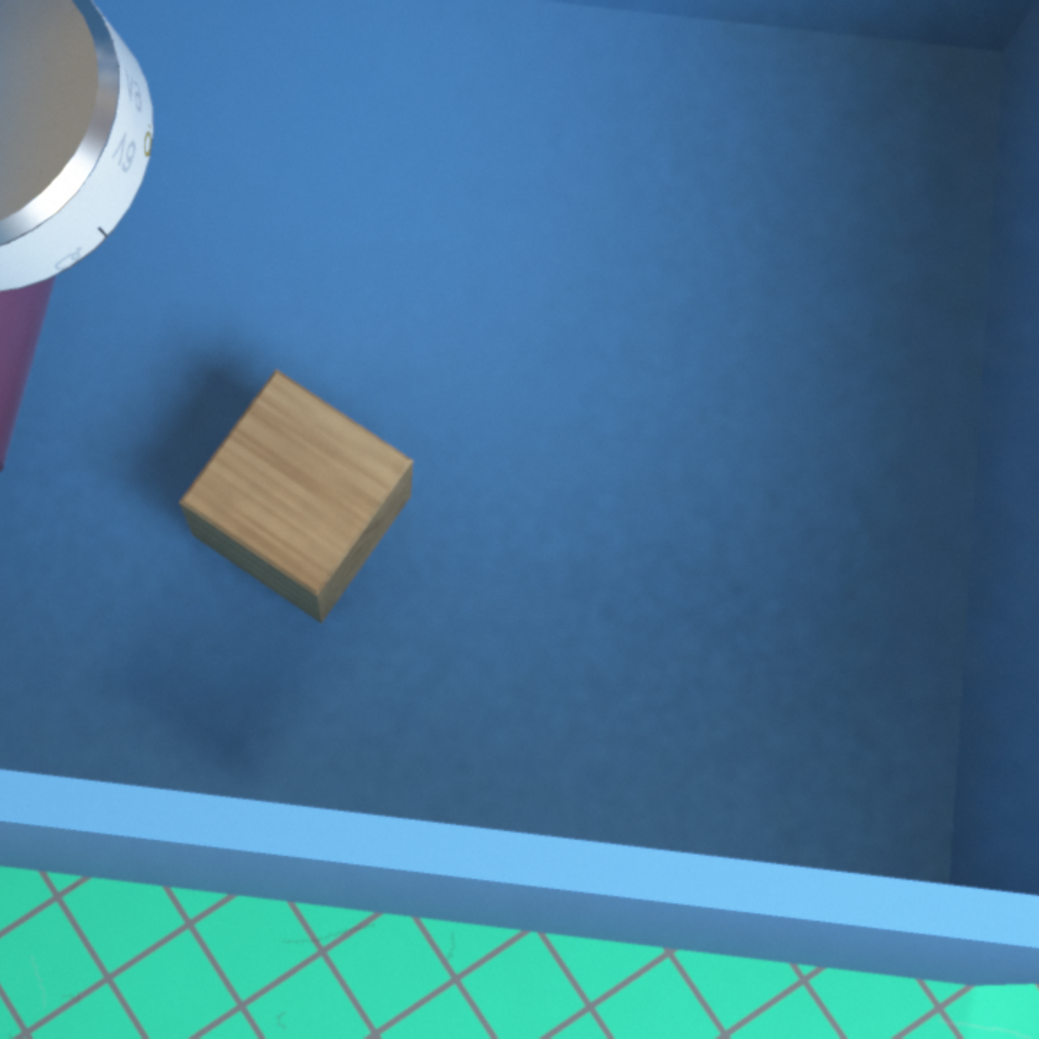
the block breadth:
2.1 inches
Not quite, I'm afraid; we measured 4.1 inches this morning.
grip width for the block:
4.1 inches
